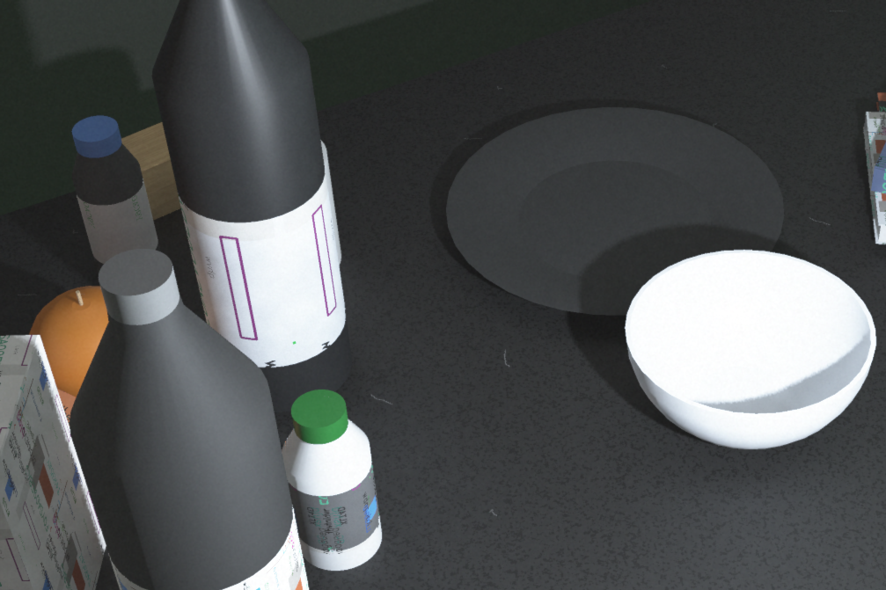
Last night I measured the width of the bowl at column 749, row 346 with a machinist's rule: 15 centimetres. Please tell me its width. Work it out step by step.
Physical size = 15.0 cm (your figure)
So the width is 15.0 cm.
